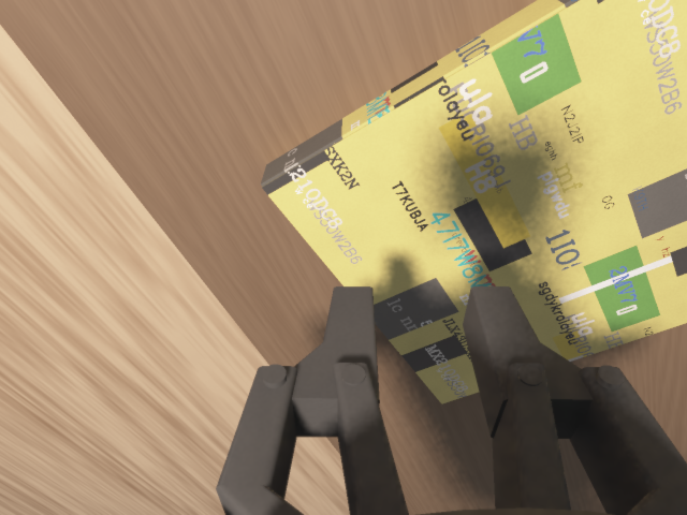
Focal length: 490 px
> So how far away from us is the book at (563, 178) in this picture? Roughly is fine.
18 cm, roughly.
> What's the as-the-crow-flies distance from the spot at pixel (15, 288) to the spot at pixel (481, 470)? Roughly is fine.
Approximately 30 cm.
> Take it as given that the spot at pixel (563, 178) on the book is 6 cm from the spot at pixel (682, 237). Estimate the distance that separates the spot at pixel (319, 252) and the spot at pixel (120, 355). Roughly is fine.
15 cm
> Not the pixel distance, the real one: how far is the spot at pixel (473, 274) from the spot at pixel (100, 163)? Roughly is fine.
Straight line: 16 cm.
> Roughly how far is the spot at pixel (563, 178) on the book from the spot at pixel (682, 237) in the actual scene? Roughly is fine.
I'll go with the given 6 cm.
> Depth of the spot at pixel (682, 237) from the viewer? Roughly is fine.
20 cm from the camera.
